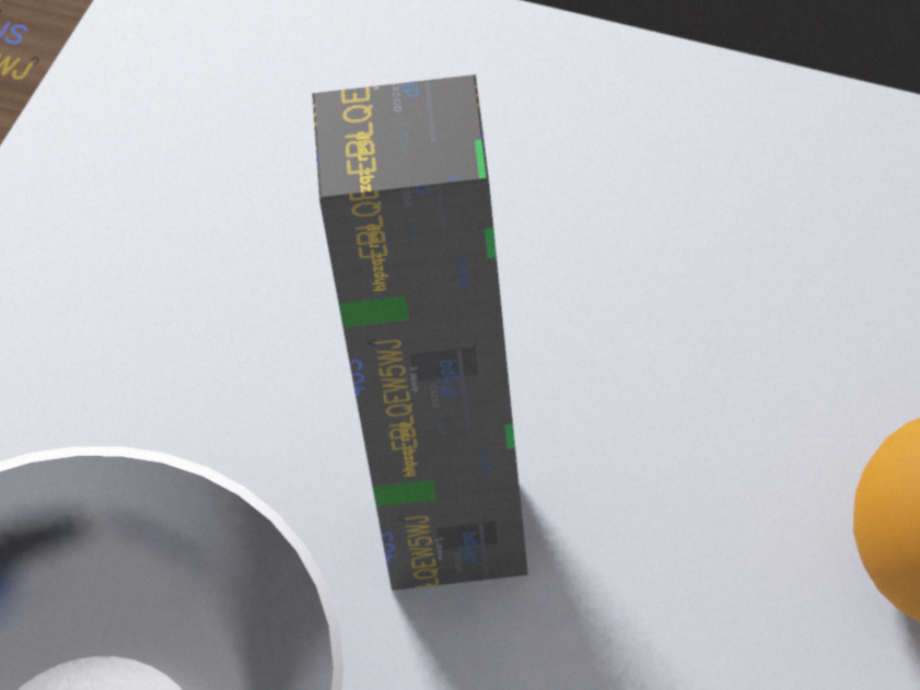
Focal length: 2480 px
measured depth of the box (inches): 26.6
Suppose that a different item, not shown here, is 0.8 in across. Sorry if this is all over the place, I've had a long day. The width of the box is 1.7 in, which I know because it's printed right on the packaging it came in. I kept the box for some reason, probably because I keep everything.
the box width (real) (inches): 1.7
